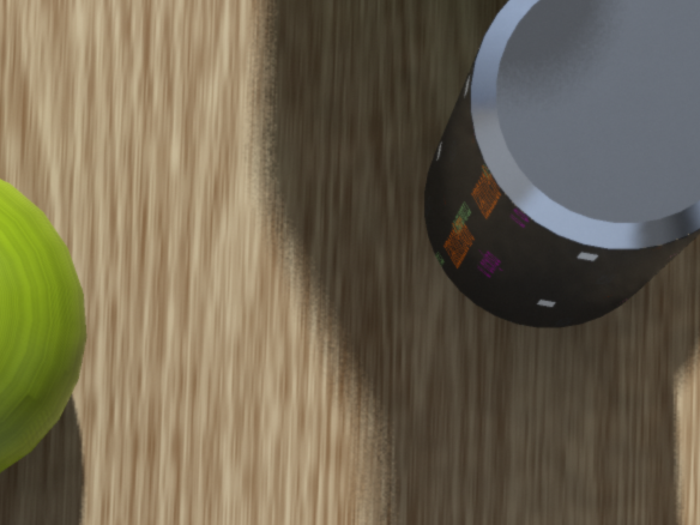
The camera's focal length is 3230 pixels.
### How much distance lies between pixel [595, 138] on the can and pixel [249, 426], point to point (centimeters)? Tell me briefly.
Around 15.2 cm.

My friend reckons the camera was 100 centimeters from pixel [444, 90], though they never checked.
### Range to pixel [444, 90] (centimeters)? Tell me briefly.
70.1 cm, roughly.

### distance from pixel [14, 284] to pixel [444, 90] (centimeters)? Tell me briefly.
That's roughly 11.7 cm.

